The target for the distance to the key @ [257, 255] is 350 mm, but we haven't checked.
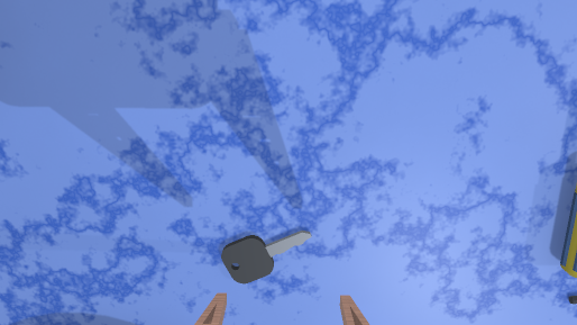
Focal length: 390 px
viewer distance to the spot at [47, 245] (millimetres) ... 183
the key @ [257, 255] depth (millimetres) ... 181
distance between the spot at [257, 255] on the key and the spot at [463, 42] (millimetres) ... 125
